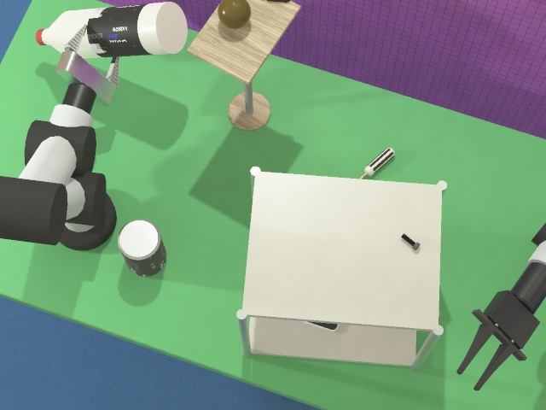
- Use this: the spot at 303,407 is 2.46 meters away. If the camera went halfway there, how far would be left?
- That would be 1.23 meters.
